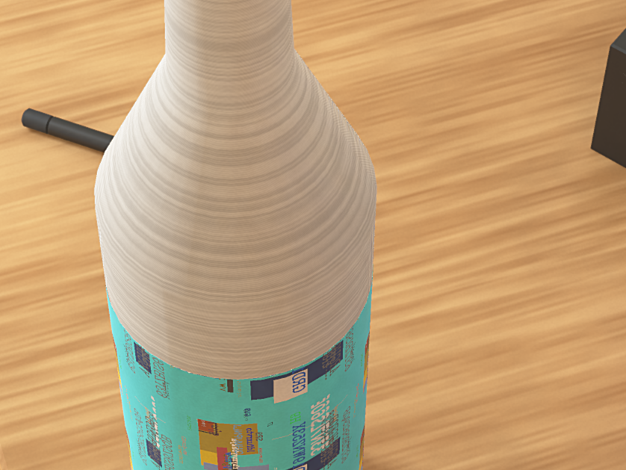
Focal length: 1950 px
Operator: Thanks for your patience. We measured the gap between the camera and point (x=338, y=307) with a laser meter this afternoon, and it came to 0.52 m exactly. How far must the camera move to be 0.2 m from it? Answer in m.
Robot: It works out to 0.32 m.
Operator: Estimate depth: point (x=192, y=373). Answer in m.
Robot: The depth is 0.528 m.
